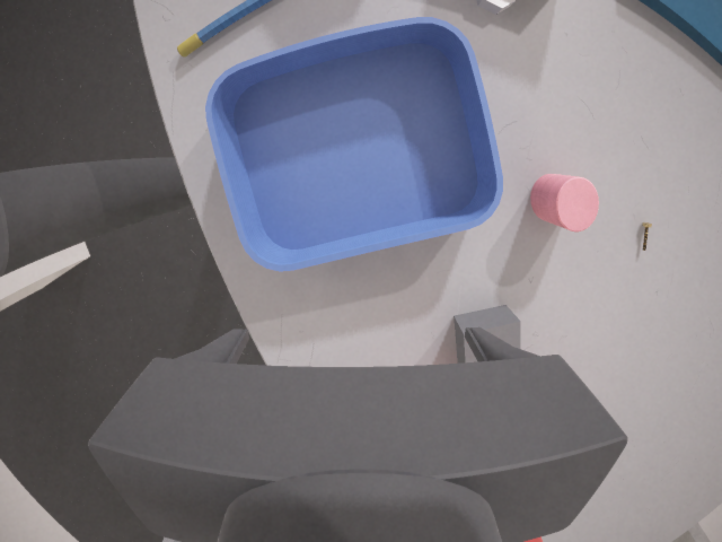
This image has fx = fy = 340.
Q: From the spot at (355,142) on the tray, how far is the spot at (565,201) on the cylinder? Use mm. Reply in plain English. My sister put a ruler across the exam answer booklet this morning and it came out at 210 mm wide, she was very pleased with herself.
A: A straight line from the spot at (355,142) on the tray to the spot at (565,201) on the cylinder would be 107 mm long.
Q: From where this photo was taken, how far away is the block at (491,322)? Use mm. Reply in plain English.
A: In camera coordinates, the block at (491,322) has a depth of 175 mm.
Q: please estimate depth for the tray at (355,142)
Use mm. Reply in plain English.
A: Relative to the camera, the tray at (355,142) sits at a depth of 160 mm.
